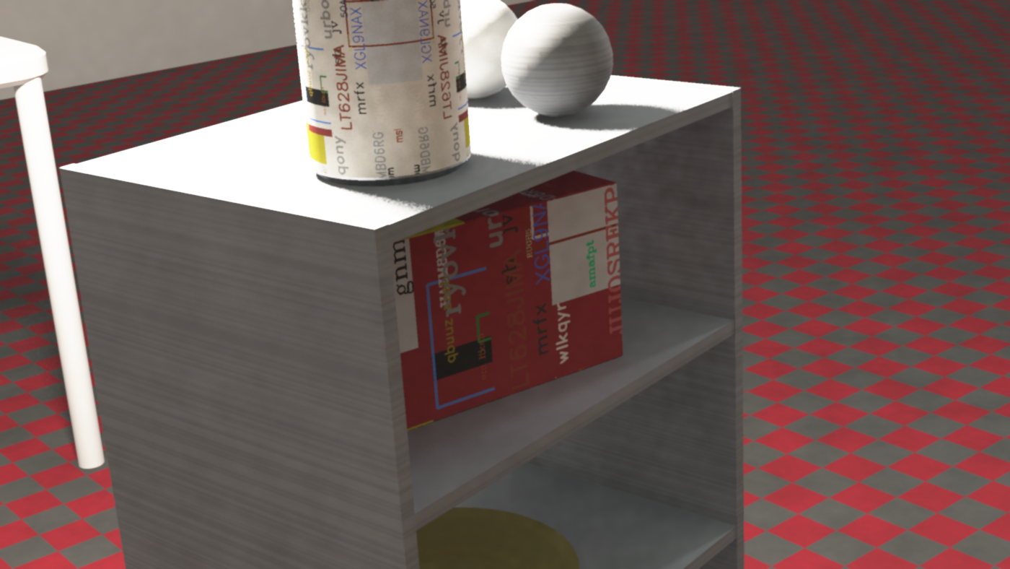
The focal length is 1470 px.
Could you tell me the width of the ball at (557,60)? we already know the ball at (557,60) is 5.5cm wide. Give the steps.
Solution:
Real size = 5.5 cm (from the question)
So the width is 5.5 cm.
